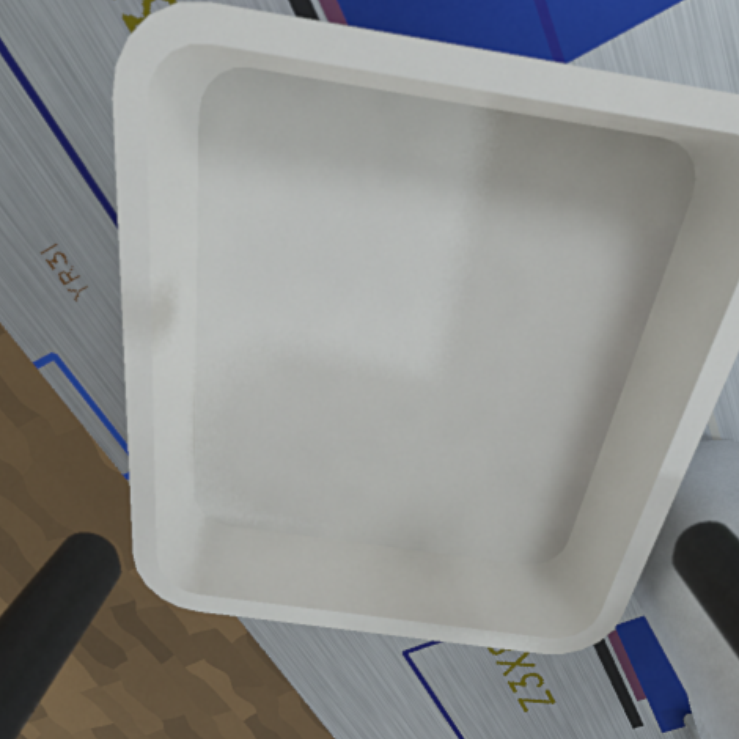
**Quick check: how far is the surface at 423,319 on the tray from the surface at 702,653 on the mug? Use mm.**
Around 116mm, point to point.

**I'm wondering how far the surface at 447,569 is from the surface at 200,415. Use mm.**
102mm

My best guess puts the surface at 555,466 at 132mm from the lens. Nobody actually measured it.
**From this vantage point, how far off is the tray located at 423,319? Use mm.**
The camera is 168mm from the tray located at 423,319.

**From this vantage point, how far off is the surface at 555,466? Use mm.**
It's roughly 185mm from the lens.

